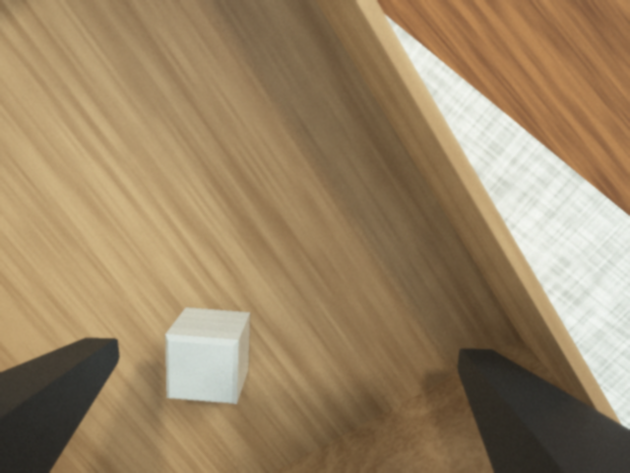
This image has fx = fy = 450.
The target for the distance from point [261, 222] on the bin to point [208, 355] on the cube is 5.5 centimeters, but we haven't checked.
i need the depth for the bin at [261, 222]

14.4 centimeters

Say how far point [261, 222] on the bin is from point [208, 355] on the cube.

4.4 centimeters

